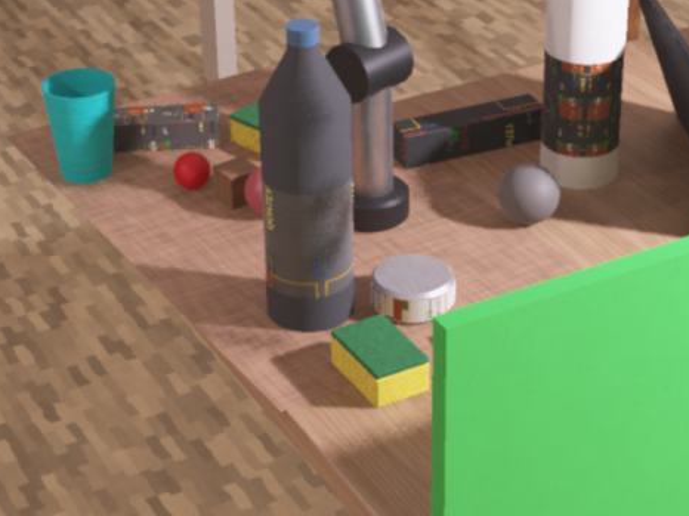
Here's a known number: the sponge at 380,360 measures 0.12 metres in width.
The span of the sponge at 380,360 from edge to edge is 0.12 metres.
